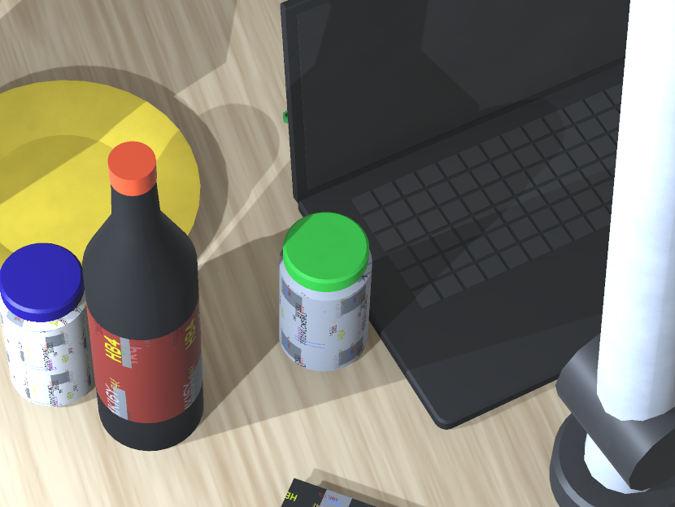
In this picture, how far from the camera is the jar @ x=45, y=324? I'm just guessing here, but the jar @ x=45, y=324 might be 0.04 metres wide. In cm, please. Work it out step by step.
Actual size: about 5.9 cm
Edges: (2, 329), (87, 320)
Size in pixels = sqrt((87 - 2)^2 + (329 - 320)^2) = 85 px
Focal length: about 2520 px
Depth = focal length * actual size / size in pixels = 2520 * 5.9 / 85 = 174.9 cm
